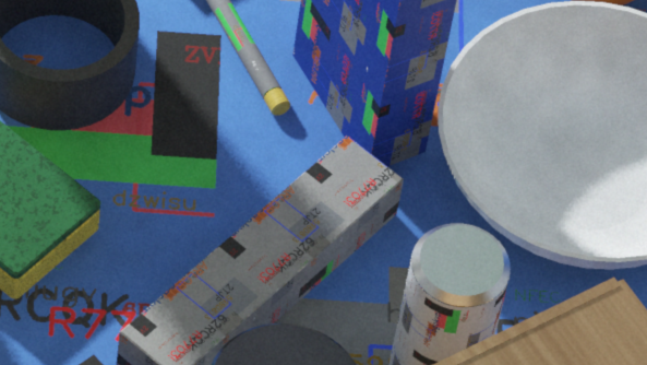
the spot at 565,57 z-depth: 2.21 metres
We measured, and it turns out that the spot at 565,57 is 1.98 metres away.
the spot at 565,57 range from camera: 1.98 metres
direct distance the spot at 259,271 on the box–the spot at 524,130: 0.19 metres
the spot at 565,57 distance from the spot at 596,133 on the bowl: 0.04 metres
